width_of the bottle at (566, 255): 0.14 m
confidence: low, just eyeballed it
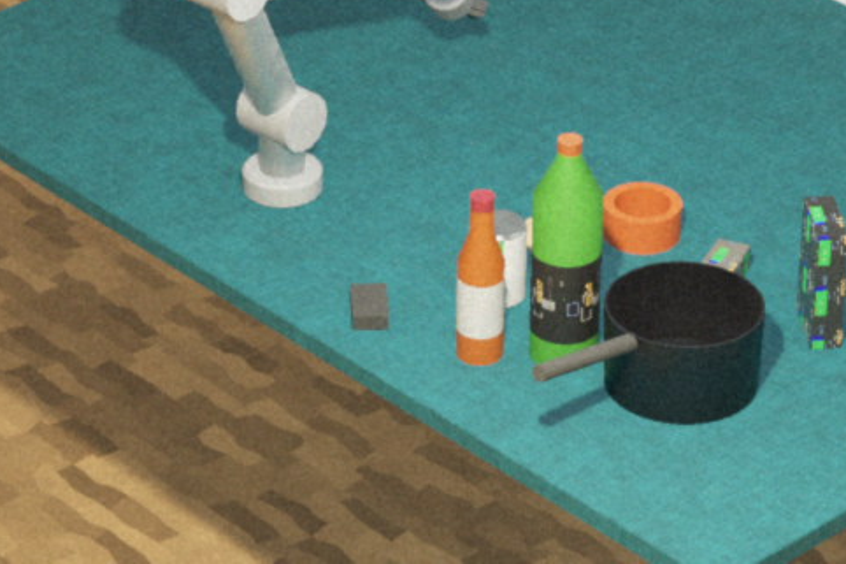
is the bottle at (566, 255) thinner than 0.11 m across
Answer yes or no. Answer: yes
